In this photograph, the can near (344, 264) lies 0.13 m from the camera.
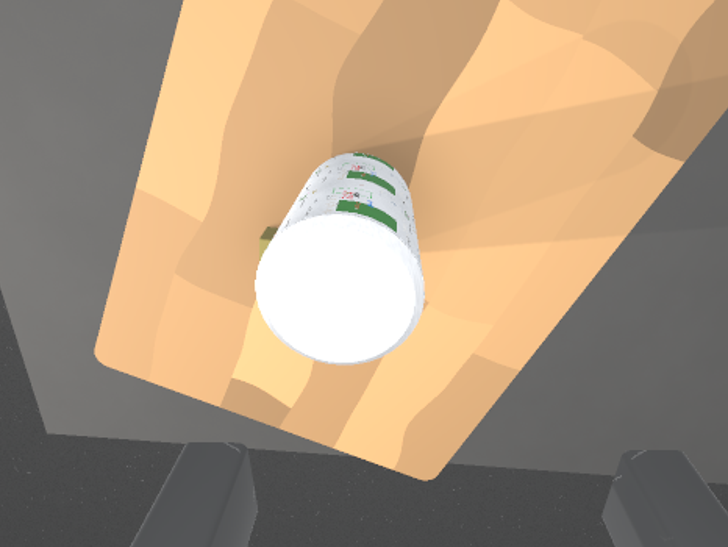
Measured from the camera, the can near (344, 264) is 0.13 m away.
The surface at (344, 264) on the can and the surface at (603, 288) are 0.16 m apart.
